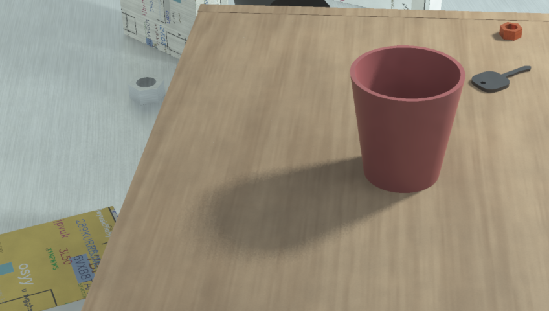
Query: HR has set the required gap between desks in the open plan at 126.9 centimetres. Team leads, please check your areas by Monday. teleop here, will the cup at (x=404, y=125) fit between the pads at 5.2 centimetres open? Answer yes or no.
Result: no
